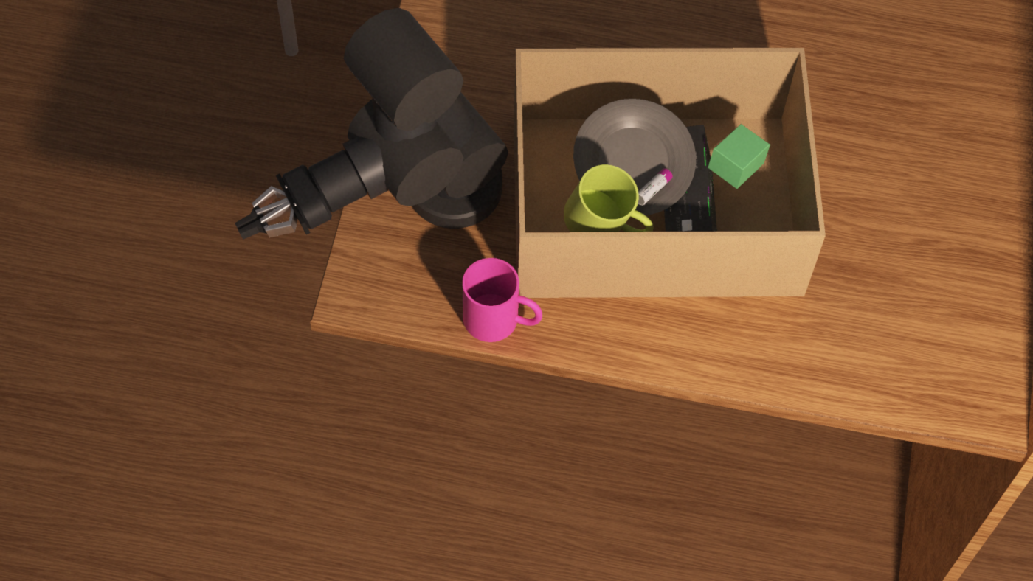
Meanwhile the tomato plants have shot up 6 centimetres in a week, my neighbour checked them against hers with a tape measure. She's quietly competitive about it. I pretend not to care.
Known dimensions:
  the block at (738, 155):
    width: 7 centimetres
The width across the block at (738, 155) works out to 7 centimetres.
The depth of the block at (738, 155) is 272 centimetres.
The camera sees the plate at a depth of 276 centimetres.
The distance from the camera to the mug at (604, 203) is 271 centimetres.
